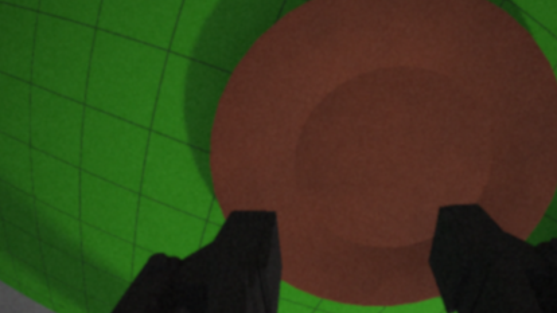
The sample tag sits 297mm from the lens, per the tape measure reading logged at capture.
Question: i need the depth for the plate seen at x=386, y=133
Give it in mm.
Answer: Somewhere near 188mm.

